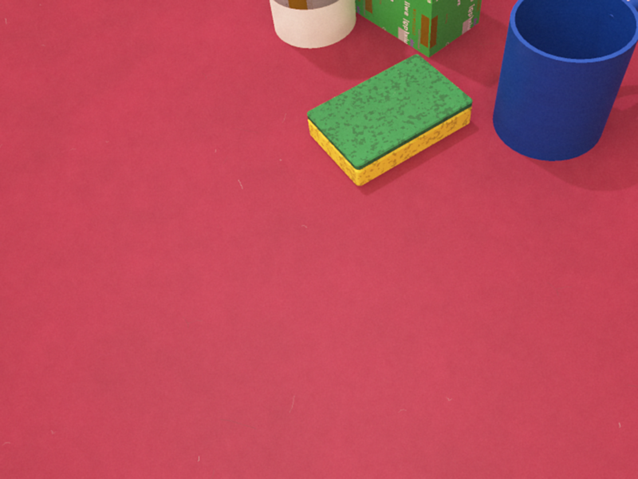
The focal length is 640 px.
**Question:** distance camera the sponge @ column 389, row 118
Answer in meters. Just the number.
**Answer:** 0.48

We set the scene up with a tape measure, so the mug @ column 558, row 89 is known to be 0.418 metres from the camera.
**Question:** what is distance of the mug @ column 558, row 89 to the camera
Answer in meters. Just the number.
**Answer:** 0.418

